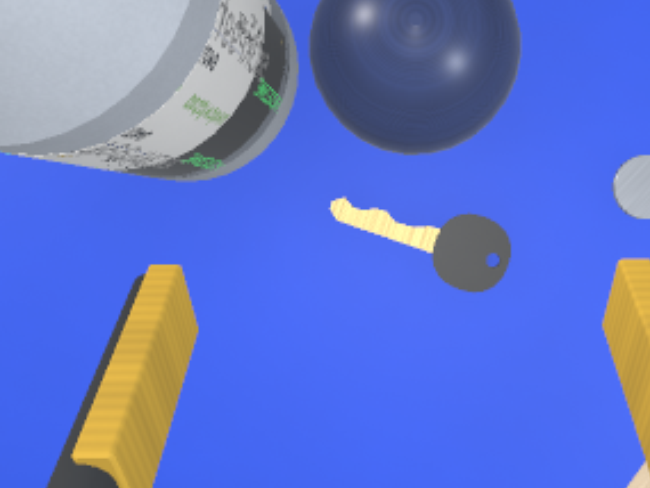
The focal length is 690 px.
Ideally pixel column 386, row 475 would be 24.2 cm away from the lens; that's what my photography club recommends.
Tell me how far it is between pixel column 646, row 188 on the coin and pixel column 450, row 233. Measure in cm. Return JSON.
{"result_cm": 5.7}
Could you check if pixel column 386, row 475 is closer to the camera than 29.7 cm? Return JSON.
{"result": true}
